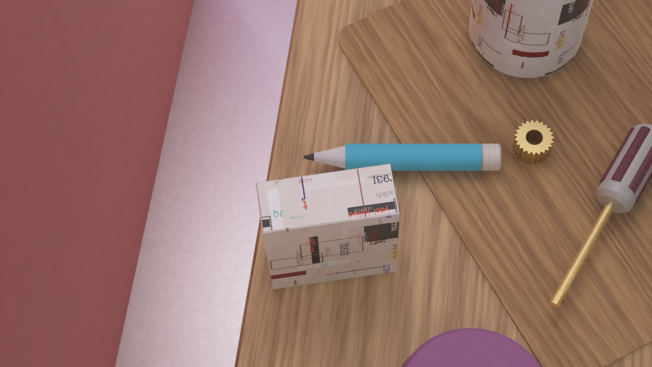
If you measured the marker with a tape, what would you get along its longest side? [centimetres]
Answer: 12.2 cm.
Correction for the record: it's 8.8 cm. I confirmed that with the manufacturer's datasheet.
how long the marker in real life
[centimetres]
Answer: 8.8 cm.
